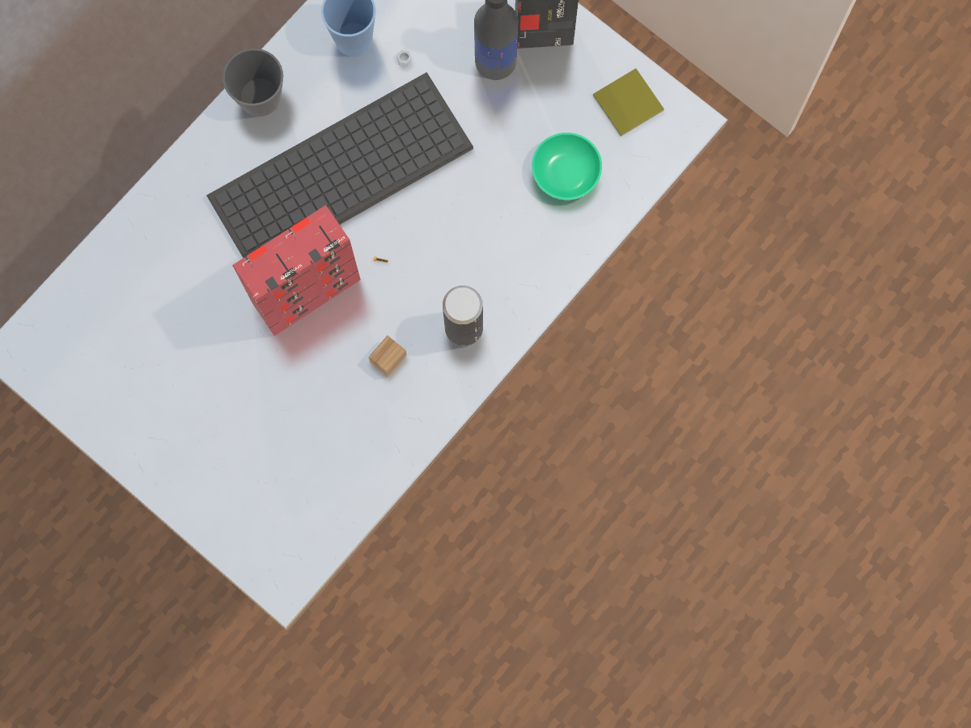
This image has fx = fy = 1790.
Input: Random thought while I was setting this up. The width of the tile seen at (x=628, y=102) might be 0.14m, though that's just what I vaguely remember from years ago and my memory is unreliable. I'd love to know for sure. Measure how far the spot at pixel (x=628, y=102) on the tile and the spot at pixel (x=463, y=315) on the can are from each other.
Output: 0.43m
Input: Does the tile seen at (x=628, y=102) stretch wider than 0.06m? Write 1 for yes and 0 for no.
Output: 1
